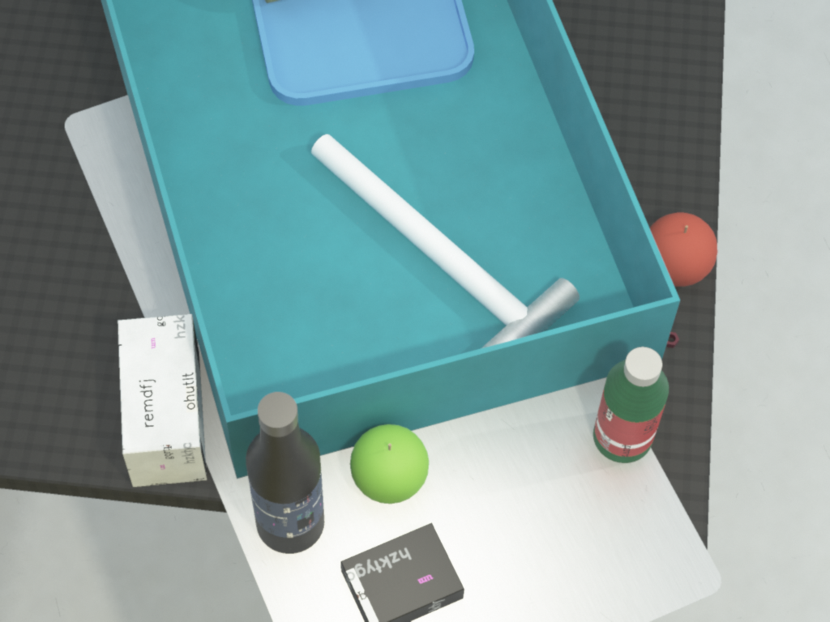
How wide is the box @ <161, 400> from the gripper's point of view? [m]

0.07 meters.

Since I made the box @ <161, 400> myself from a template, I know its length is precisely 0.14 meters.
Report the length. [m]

0.14 meters.

